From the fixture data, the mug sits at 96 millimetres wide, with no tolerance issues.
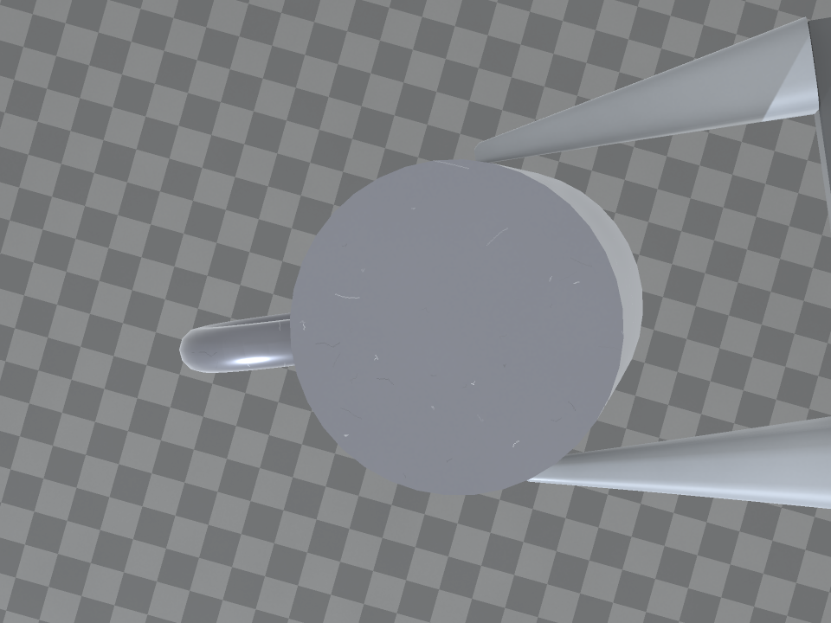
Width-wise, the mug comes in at 96 millimetres.
